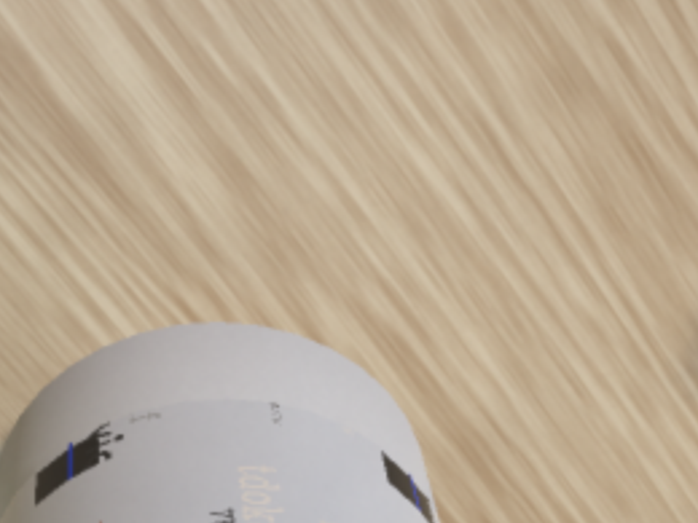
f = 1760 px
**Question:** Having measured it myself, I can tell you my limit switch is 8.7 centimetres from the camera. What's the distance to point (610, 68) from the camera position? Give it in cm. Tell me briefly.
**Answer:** In camera coordinates, point (610, 68) has a depth of 18.3 centimetres.

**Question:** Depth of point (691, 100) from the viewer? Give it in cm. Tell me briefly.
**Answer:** Point (691, 100) is at a depth of 18.6 centimetres.

